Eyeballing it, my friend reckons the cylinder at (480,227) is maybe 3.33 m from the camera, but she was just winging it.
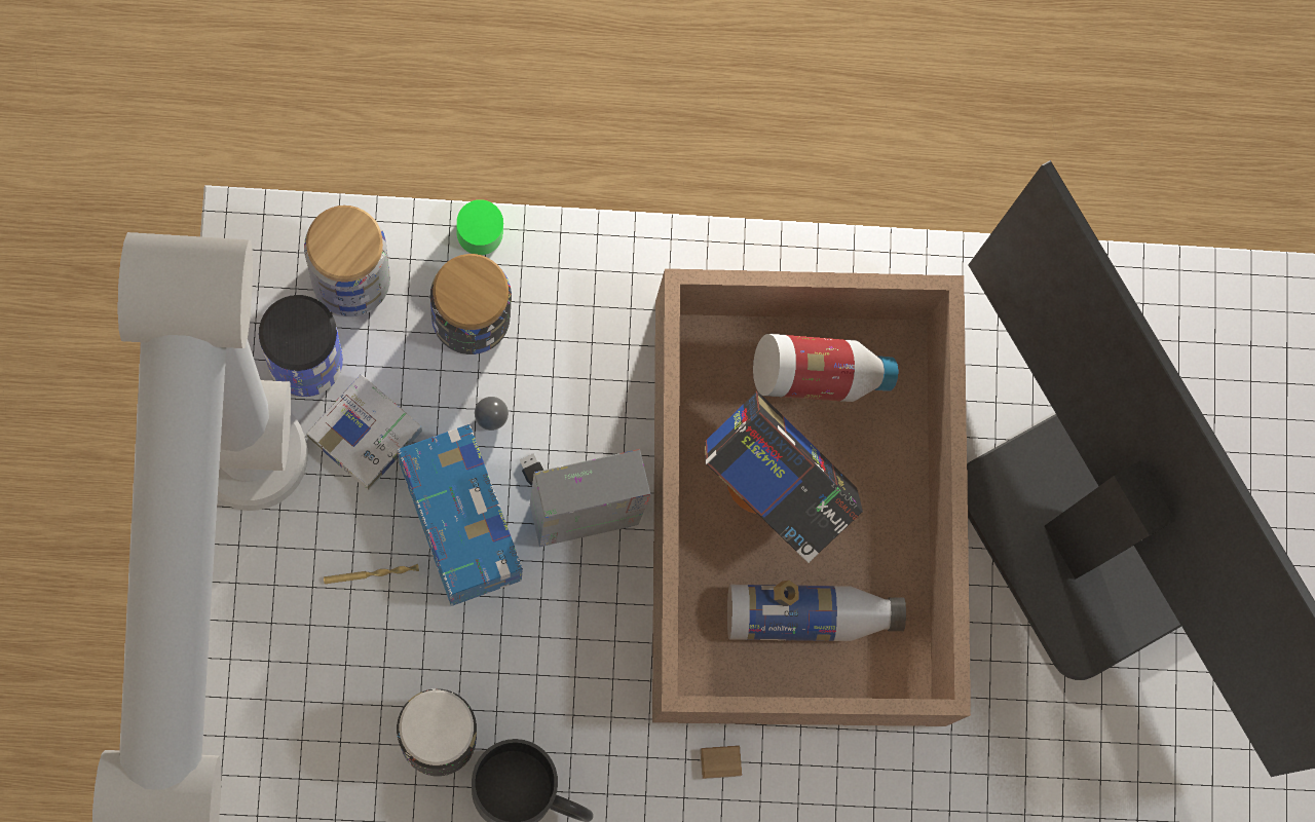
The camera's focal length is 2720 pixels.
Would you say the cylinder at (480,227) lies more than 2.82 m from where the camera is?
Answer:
No
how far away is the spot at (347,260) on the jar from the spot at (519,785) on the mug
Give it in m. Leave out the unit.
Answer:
0.48
